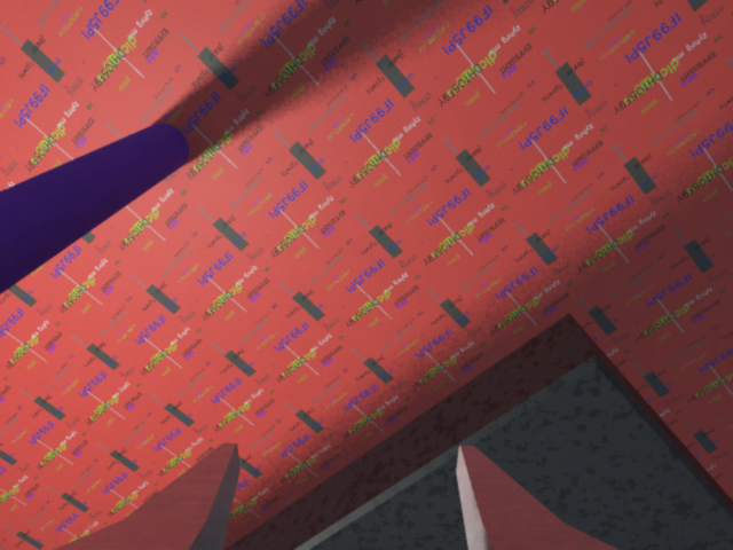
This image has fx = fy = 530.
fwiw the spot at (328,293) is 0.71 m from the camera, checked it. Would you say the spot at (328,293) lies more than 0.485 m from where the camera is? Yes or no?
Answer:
Yes
